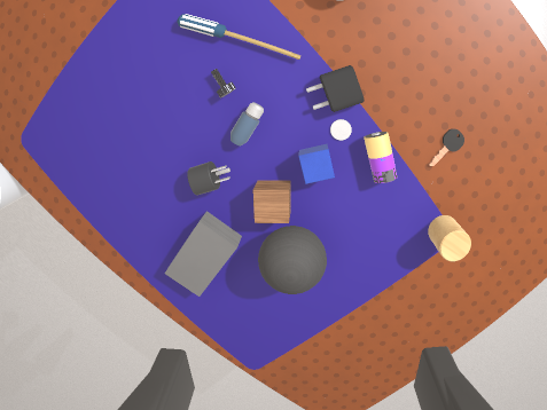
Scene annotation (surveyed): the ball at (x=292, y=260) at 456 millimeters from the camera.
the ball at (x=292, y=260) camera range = 456 millimeters
